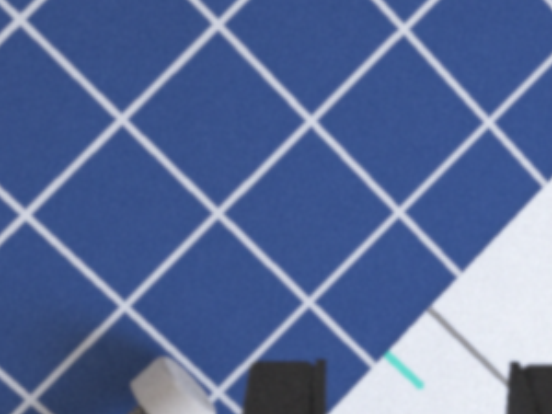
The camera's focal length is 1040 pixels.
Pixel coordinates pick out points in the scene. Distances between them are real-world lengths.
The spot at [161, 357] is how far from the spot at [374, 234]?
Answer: around 4.7 centimetres
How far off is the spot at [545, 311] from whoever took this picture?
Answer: around 20.8 centimetres
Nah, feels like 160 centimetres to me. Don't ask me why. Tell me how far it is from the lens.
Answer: around 20.8 centimetres
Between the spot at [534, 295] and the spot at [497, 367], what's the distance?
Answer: around 1.6 centimetres
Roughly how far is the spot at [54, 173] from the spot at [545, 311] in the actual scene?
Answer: around 10 centimetres
